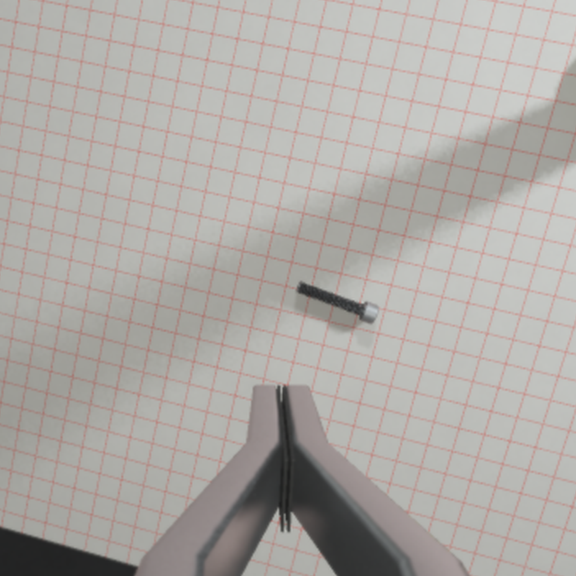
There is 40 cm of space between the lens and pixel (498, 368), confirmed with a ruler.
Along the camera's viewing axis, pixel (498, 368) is 40 cm out.
